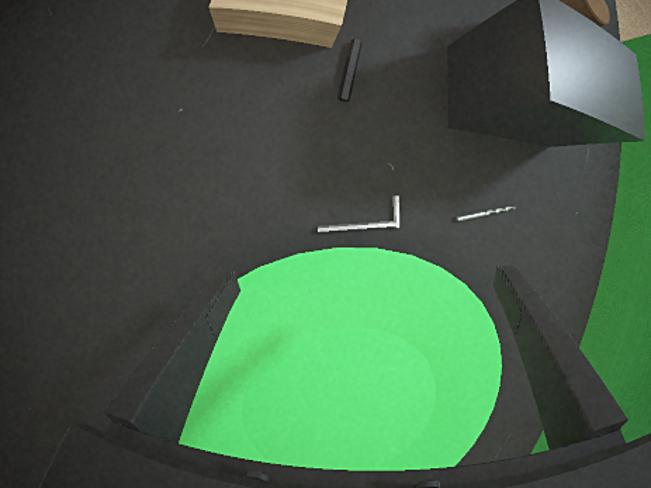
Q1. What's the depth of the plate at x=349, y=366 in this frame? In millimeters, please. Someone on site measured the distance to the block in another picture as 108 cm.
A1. 202

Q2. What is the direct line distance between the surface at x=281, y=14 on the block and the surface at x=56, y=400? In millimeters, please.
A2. 317

